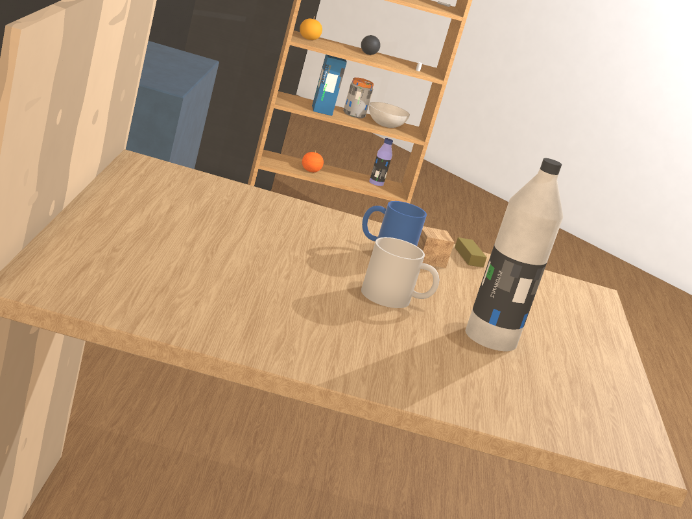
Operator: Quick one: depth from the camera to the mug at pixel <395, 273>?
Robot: about 188 centimeters
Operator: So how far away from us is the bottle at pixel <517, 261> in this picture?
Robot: about 181 centimeters
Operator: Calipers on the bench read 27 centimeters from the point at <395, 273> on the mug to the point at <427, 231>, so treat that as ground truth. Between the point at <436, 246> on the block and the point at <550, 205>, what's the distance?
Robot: about 37 centimeters
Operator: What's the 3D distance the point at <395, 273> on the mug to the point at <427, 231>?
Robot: 27 centimeters
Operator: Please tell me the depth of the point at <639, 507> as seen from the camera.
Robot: about 299 centimeters
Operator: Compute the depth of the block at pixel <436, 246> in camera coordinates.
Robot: about 211 centimeters
